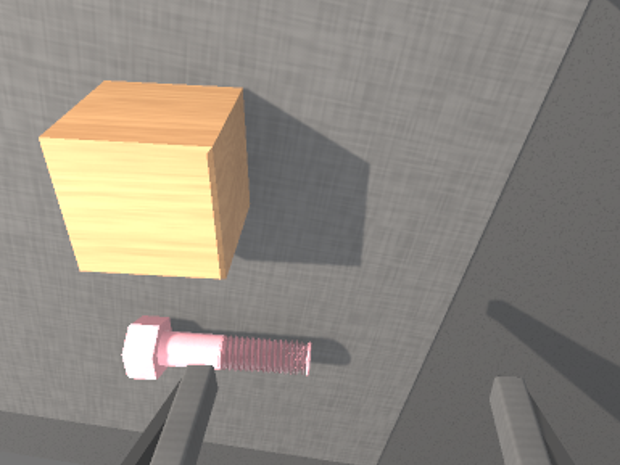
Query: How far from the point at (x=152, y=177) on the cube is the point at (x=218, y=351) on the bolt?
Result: Approx. 11.1 cm
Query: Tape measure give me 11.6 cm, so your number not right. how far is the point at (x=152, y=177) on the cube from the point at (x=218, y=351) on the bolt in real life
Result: 11.6 cm
